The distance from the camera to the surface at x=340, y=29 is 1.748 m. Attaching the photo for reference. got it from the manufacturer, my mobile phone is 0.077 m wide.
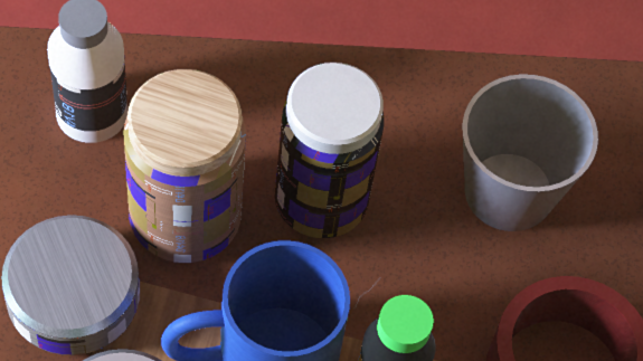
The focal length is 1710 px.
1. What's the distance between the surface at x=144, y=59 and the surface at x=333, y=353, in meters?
0.237
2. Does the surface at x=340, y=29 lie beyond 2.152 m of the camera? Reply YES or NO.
NO.
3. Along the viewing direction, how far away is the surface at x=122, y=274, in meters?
0.895
